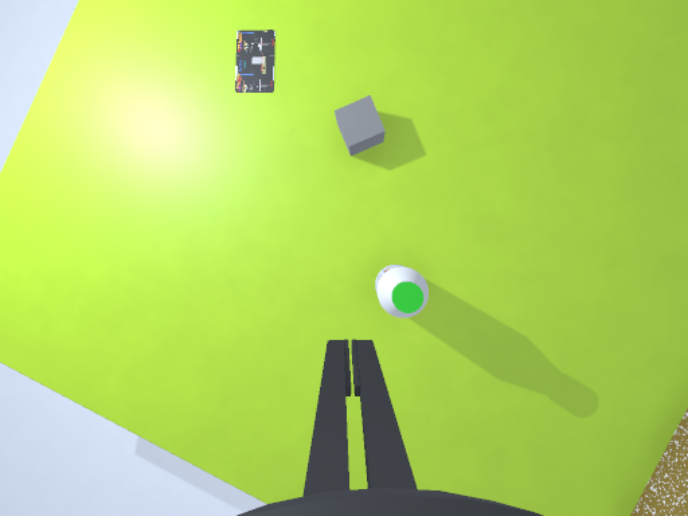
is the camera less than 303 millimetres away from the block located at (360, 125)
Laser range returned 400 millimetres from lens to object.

No.

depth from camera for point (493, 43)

431 millimetres.

